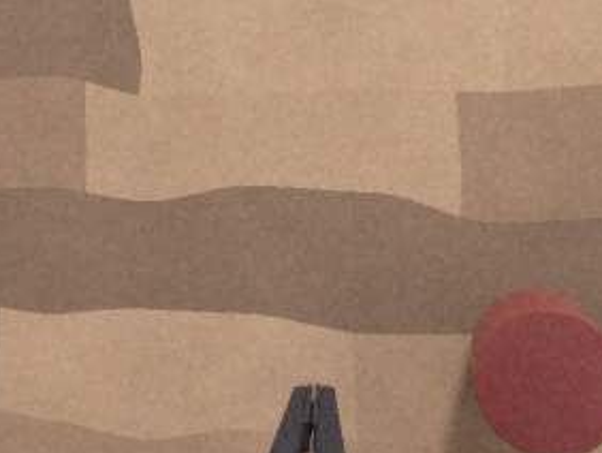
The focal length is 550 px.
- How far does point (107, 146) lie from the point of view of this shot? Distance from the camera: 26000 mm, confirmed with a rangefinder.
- It looks closer to 185 mm, so I'd double-check that 26000 mm.
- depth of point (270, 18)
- Around 167 mm.
